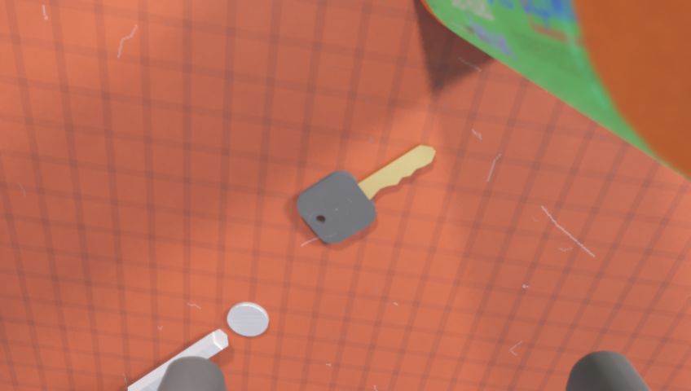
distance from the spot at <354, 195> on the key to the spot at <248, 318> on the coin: 7.7 cm
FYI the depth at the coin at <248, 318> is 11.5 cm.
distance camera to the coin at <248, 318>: 11.5 cm
